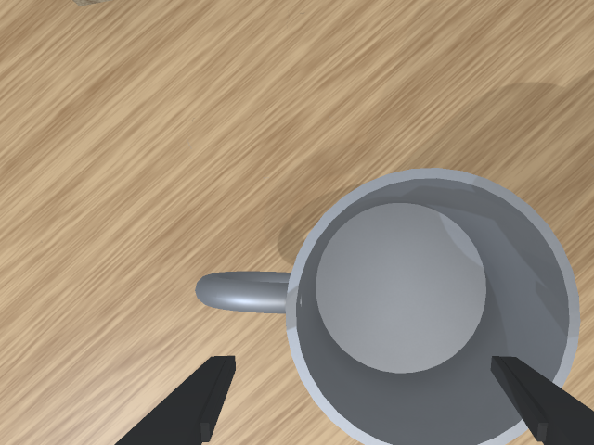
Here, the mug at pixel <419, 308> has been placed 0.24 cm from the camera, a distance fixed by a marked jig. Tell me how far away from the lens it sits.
That 0.24 cm doesn't fit this picture. I'd estimate 20.7 cm.

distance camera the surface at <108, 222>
22.9 cm

